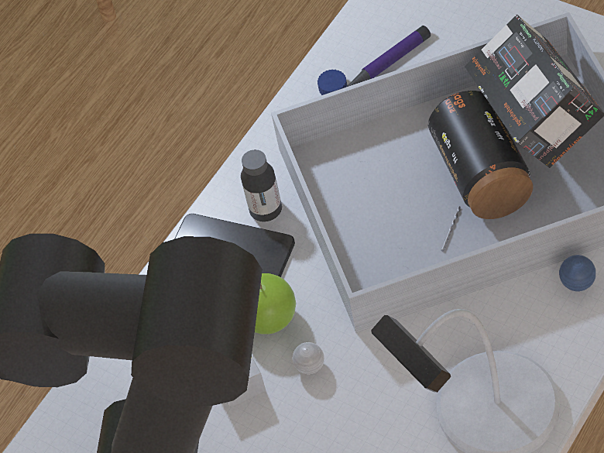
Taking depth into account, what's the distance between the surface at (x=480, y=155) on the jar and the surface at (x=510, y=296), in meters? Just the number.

0.17

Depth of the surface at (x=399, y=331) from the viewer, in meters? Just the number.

1.79

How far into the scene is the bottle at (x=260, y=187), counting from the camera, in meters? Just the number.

2.15

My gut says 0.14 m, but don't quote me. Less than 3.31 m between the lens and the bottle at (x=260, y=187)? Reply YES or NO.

YES.

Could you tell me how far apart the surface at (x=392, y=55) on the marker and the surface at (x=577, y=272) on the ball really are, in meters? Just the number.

0.43

